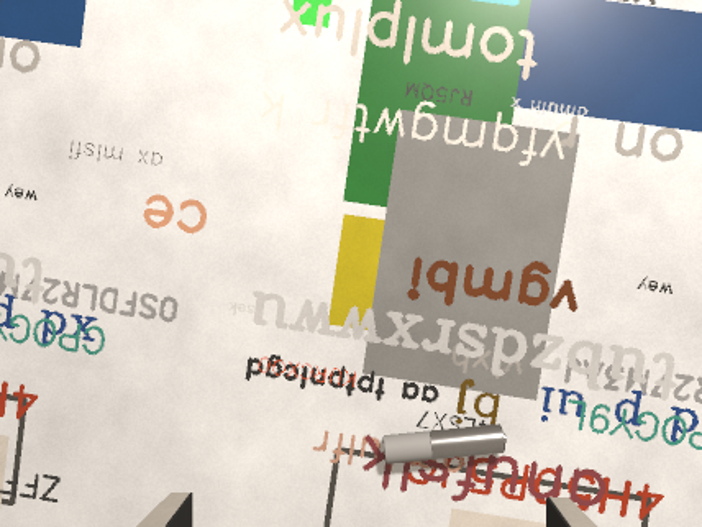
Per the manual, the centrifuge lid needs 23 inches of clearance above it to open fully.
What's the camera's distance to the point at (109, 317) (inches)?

roughly 9.7 inches

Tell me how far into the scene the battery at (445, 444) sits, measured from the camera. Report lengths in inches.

roughly 9 inches

